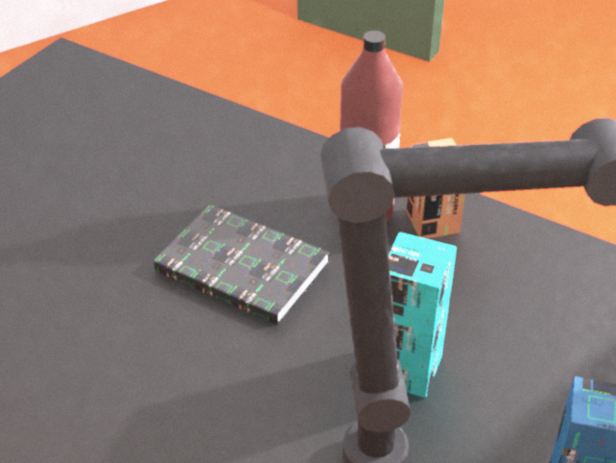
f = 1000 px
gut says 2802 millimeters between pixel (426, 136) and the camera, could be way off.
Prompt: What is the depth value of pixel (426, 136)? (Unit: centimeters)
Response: About 321 cm

